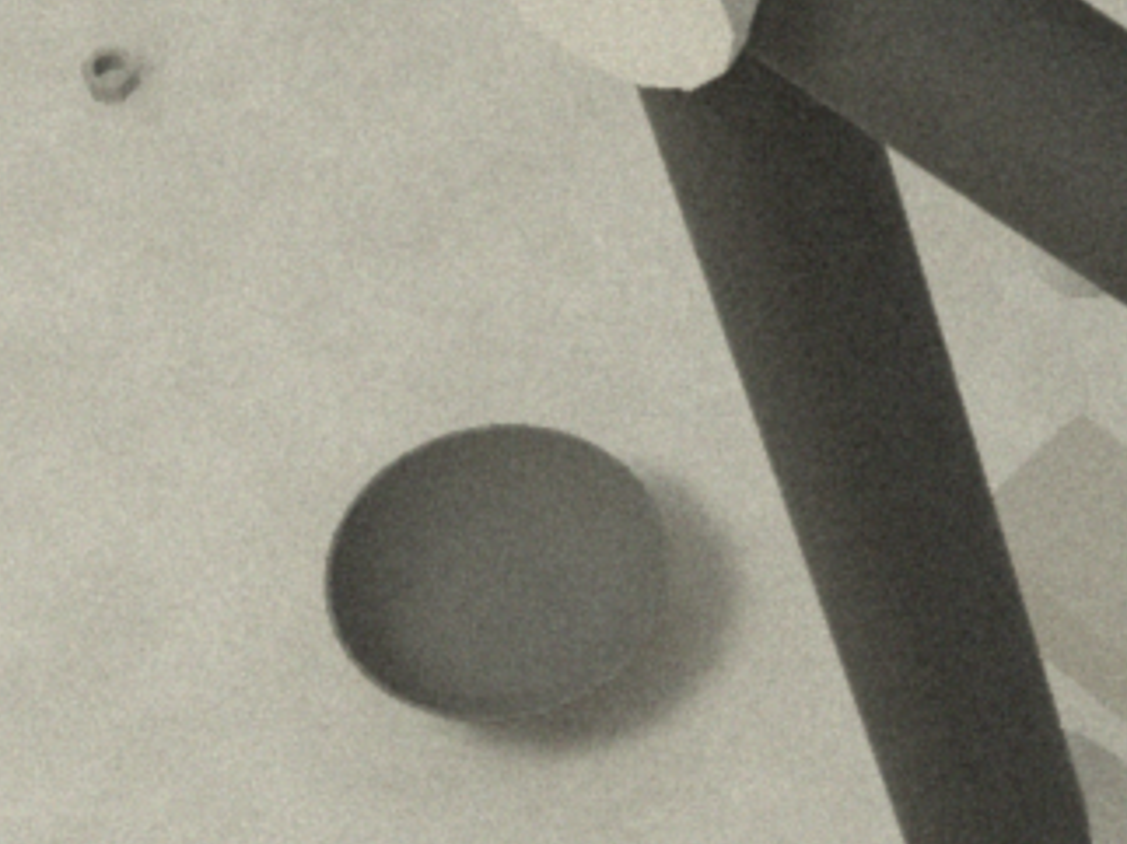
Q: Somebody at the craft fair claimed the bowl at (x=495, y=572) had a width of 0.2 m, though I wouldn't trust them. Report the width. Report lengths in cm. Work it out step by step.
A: Depth ≈ 225.3 cm
Edges: (333, 628), (658, 519)
Size in the image = √((658 - 333)² + (628 - 519)²) = 343 px
Focal length ≈ 4850 px
True size = depth · size in the image / focal length = 225.3 · 343 / 4850 = 15.9 cm
